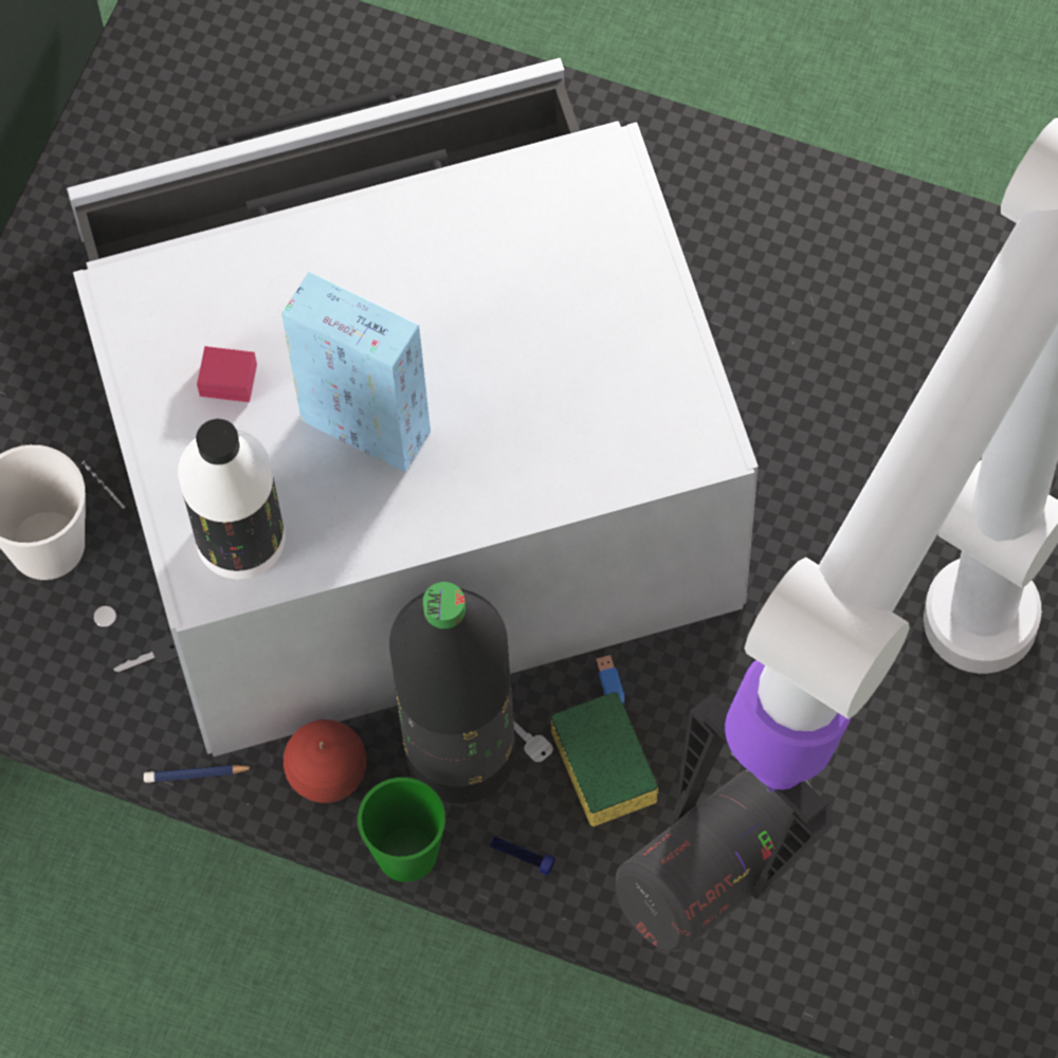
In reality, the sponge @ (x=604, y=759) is 0.06 m wide.
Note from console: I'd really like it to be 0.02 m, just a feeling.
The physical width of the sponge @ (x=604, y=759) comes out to 0.06 m.
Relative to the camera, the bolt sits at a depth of 2.82 m.
